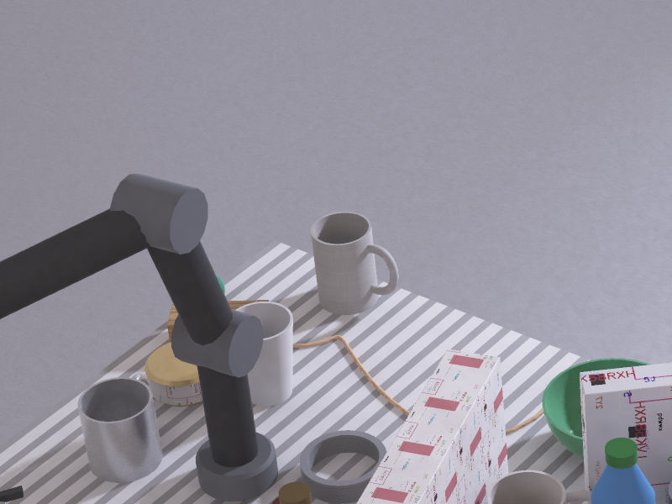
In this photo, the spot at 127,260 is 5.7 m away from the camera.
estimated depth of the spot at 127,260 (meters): 5.7
